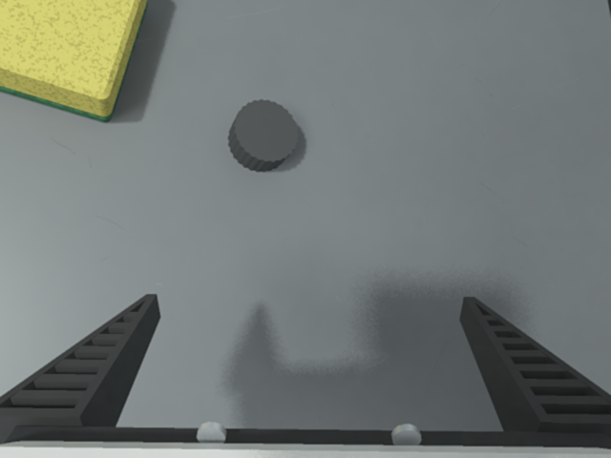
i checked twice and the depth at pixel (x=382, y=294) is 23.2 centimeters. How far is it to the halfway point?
11.6 centimeters.
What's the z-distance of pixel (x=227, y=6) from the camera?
23.4 centimeters.
